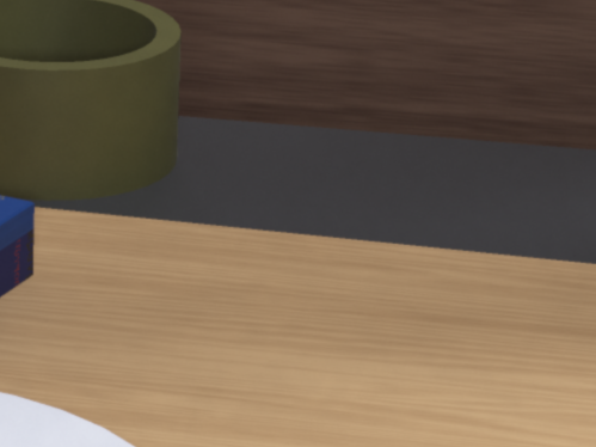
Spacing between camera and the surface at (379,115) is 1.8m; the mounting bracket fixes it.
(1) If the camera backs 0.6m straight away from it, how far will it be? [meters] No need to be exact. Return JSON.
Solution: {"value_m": 2.4}
